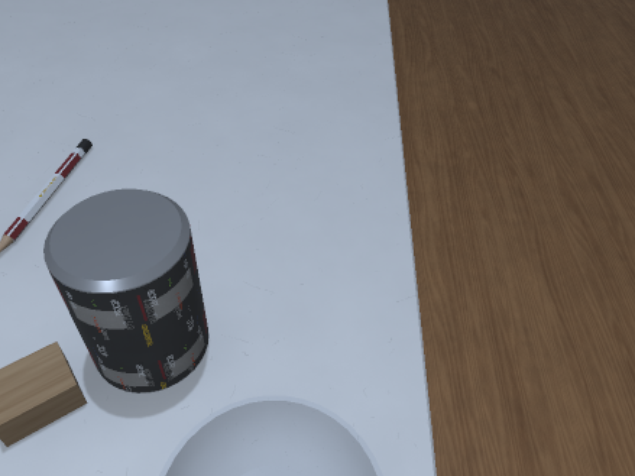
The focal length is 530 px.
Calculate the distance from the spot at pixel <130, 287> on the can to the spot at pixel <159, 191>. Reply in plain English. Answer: The Euclidean distance from the spot at pixel <130, 287> on the can to the spot at pixel <159, 191> measures 21.7 cm.
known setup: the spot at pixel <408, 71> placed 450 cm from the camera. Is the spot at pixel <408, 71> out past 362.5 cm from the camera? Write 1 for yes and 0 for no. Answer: 1
